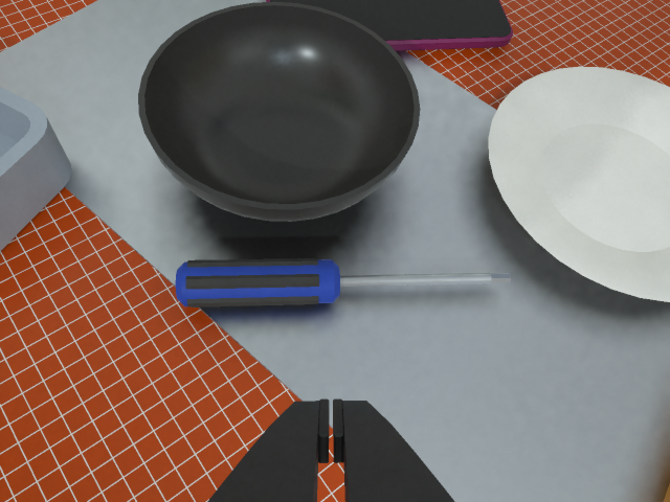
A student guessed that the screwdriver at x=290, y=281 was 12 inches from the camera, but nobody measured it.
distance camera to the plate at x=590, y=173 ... 12.4 inches
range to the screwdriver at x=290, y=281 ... 9.6 inches
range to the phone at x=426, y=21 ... 14.1 inches
